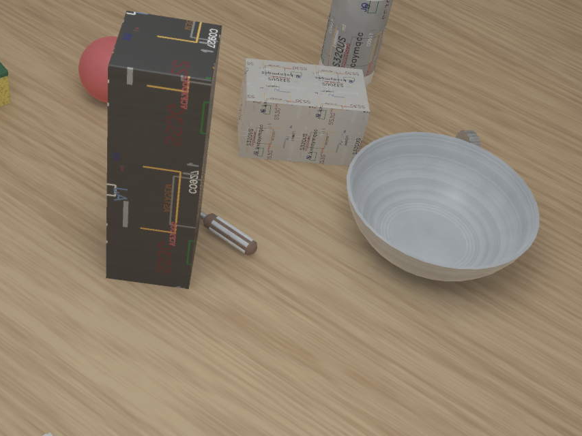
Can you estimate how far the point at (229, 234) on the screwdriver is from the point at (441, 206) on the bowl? about 21.7 centimeters
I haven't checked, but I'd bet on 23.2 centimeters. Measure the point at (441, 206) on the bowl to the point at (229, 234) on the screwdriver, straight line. about 21.7 centimeters
